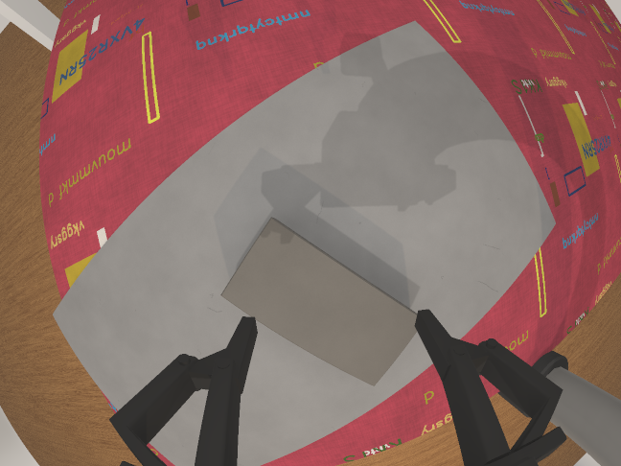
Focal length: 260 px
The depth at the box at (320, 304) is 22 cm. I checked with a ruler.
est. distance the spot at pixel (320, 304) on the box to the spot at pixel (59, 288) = 37.8 cm.
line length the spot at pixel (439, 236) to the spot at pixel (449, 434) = 225 cm.
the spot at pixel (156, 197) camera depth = 25.5 cm.
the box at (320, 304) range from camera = 22 cm.
